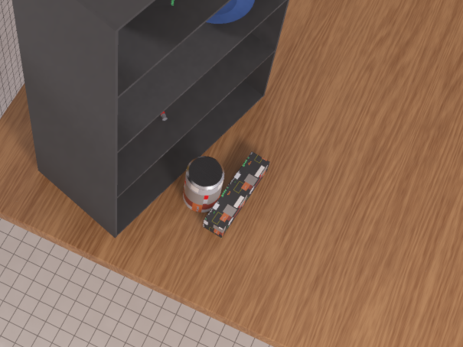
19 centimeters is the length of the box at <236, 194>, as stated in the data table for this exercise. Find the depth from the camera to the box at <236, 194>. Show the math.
True size = 19.0 cm (your figure)
Edges: (211, 231), (261, 157)
Apparent size = √((261 − 211)² + (231 − 157)²) = 89 px
Focal length ≈ 920 px
Distance = focal length × true size ÷ apparent size = 920 × 19.0 ÷ 89 = 196.4 cm
